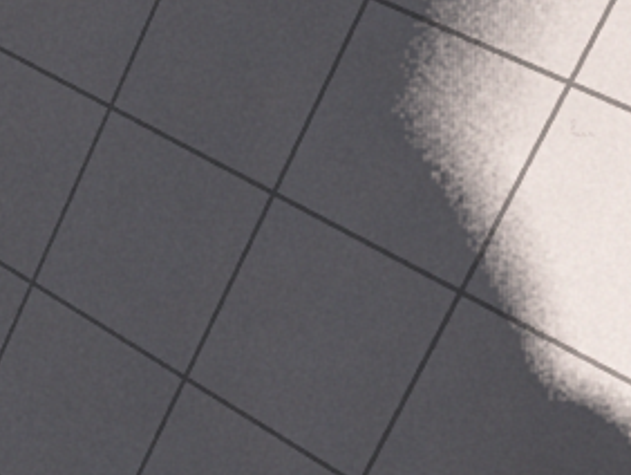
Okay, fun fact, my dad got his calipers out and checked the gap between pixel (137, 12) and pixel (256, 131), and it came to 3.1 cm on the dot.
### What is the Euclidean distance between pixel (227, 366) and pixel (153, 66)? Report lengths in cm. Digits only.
5.3

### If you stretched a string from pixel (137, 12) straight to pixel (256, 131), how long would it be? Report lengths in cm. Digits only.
3.1

